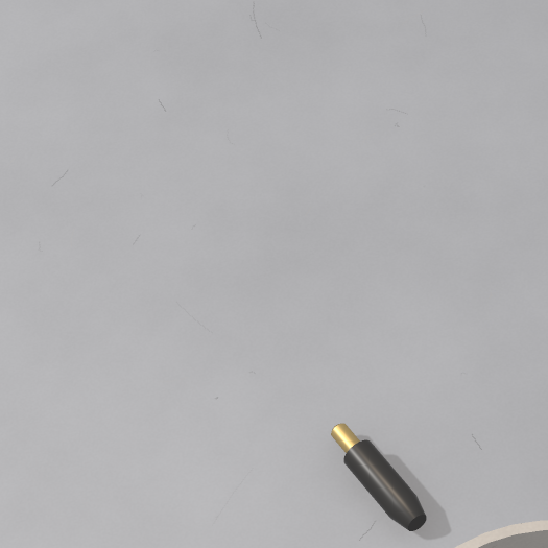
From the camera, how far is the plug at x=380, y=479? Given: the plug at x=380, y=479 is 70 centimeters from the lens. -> 70 centimeters
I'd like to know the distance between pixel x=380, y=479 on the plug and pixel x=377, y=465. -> approximately 0.5 centimeters
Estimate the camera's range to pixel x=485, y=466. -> approximately 71 centimeters
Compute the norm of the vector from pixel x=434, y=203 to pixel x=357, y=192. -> approximately 2.5 centimeters
